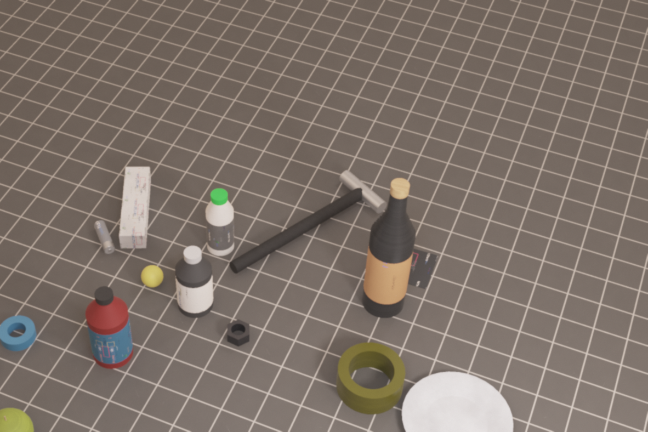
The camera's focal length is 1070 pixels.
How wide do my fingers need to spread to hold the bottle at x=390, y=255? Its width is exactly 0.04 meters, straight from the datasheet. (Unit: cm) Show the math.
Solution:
Physical size = 4.0 cm (as stated)
Answer: 4.0 cm
